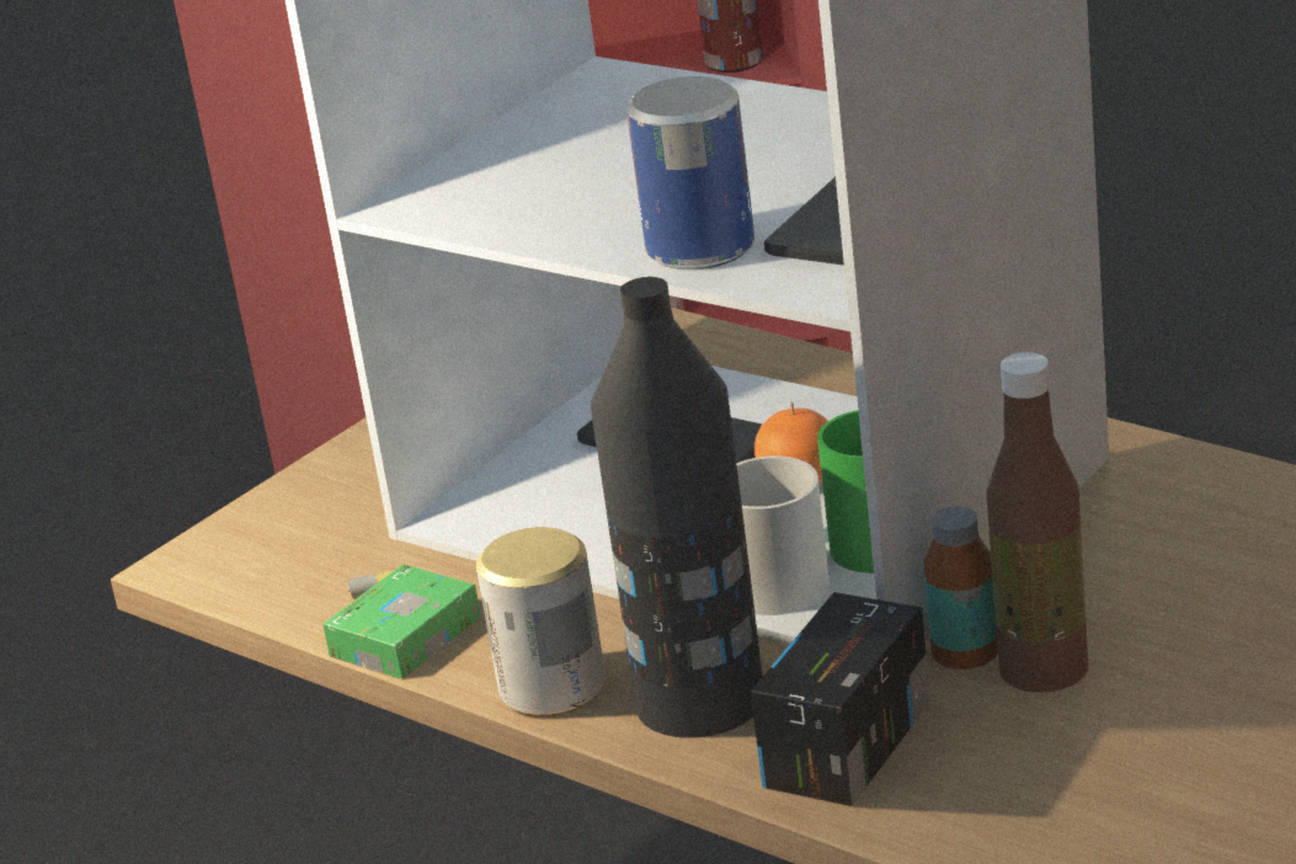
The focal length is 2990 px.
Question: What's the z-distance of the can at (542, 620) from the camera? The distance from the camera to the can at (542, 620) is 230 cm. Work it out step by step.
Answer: Distance from the camera: about 230.0 cm (your figure)
So the depth is 230.0 cm.
